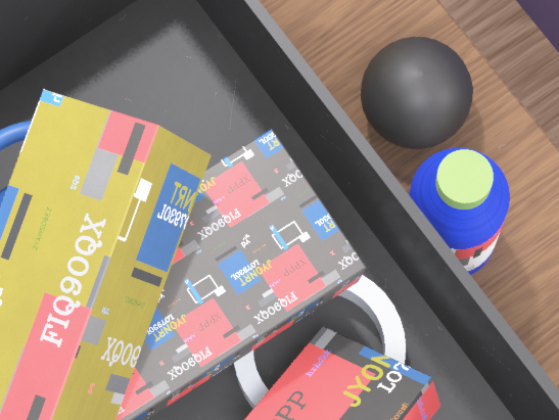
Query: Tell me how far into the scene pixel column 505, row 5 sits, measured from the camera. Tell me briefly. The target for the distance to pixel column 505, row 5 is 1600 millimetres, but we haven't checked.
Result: Close to 2124 millimetres.
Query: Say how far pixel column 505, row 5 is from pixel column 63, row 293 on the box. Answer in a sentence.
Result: I get 1293 millimetres.
